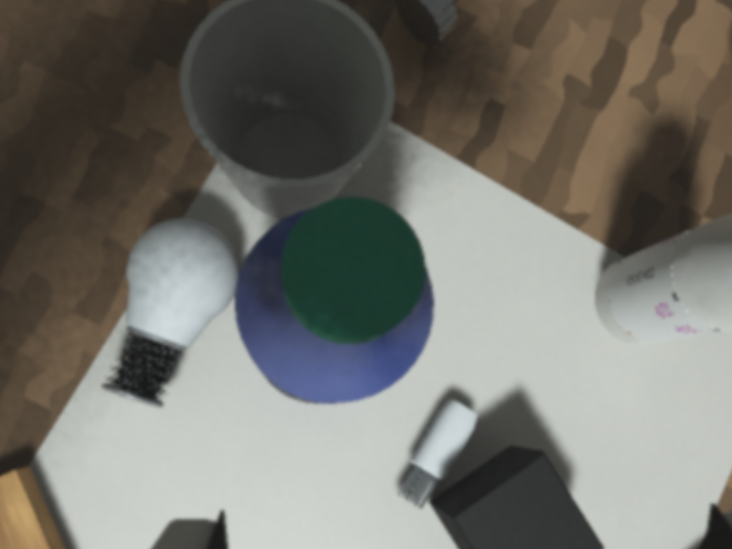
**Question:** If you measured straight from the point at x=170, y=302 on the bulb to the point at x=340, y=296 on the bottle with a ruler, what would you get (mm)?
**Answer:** About 150 mm

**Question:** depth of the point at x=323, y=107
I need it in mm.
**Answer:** About 322 mm

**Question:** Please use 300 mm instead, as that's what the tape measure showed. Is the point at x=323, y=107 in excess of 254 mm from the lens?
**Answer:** Yes

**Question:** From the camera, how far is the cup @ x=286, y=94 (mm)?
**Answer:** About 299 mm

